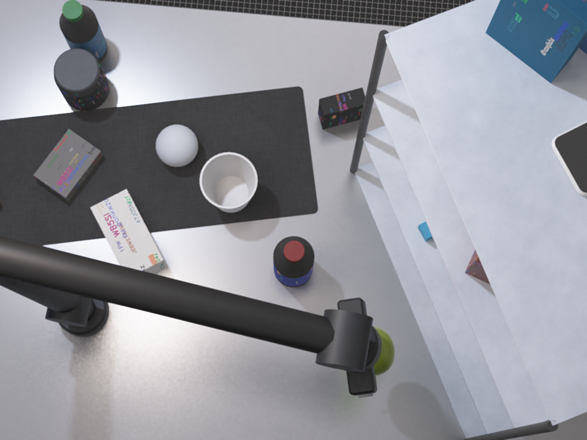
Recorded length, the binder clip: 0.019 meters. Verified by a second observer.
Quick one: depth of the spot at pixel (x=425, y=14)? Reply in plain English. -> The spot at pixel (x=425, y=14) has a depth from the camera of 2.75 meters.
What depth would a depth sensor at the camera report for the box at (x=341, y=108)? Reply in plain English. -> Measured from the camera, the box at (x=341, y=108) is 1.99 meters away.
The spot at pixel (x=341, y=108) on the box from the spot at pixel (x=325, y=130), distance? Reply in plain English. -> The distance from the spot at pixel (x=341, y=108) on the box to the spot at pixel (x=325, y=130) is 0.09 meters.
